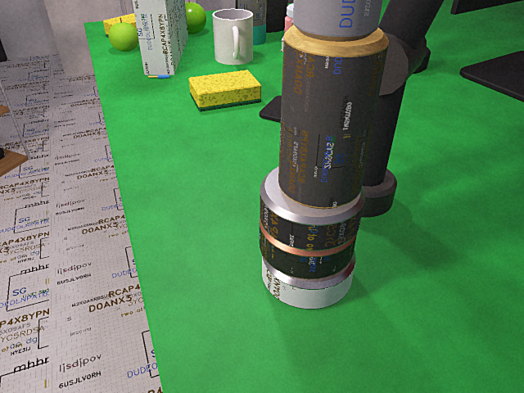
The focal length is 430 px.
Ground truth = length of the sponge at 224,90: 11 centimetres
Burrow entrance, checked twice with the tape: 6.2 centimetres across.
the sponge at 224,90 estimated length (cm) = 11
